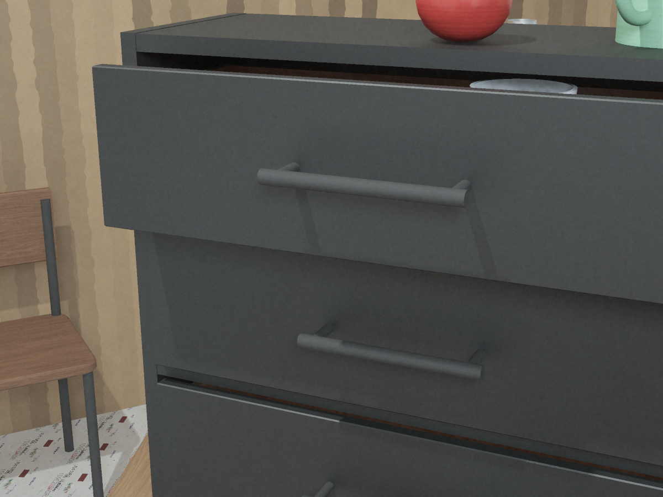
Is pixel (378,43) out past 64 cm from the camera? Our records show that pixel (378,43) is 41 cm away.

no

